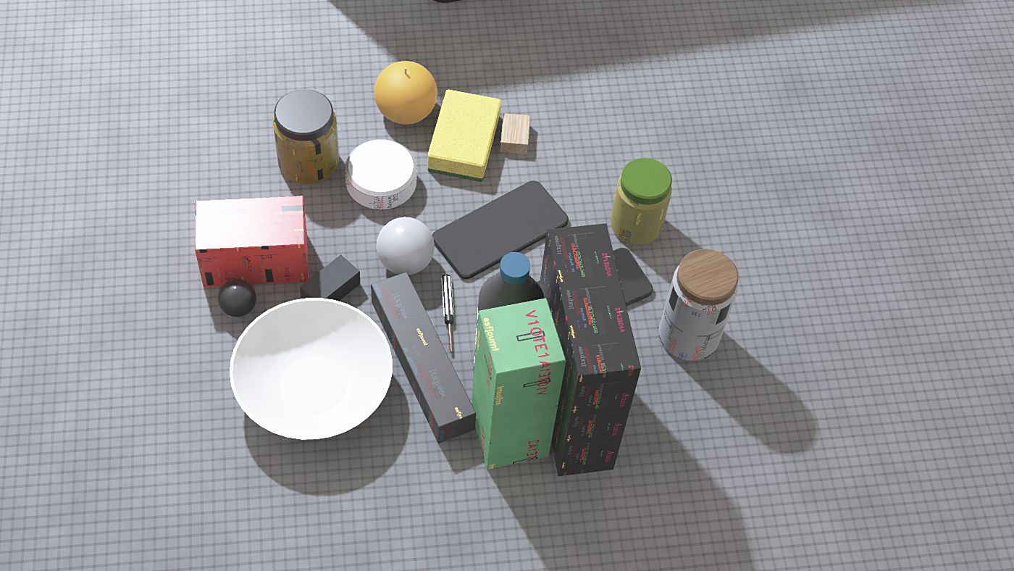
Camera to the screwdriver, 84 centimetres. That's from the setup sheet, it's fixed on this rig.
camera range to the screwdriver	84 centimetres
